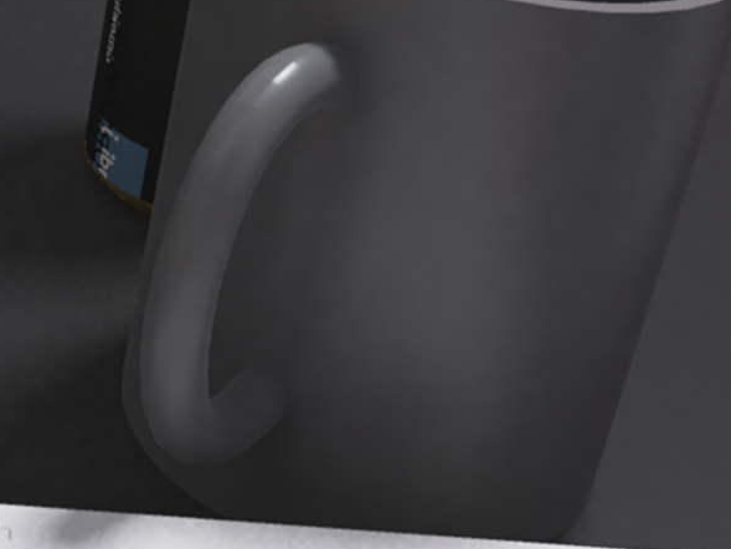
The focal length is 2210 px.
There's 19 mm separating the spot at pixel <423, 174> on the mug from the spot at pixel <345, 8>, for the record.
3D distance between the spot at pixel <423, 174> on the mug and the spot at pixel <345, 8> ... 19 mm
